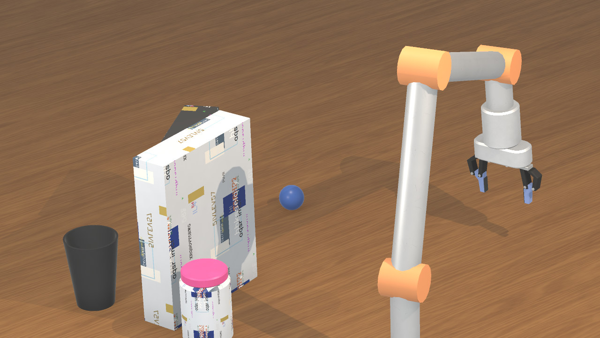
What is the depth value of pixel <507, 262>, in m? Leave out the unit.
3.35
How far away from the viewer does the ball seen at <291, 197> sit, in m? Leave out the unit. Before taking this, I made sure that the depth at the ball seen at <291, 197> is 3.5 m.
3.5
